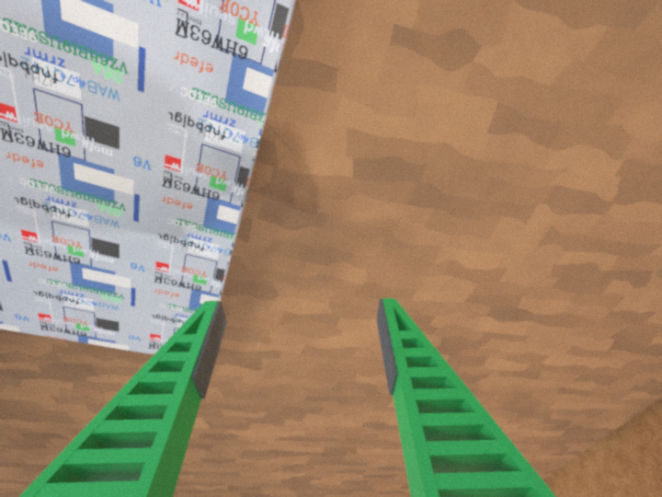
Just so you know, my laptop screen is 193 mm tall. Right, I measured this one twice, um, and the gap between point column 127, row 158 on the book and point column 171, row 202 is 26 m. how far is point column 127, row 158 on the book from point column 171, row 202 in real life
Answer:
I think there's been a mix-up: it looks like 26 mm, not 26 m.
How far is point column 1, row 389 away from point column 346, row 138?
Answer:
roughly 345 mm
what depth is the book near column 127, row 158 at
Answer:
roughly 144 mm
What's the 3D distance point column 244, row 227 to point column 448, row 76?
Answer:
roughly 128 mm
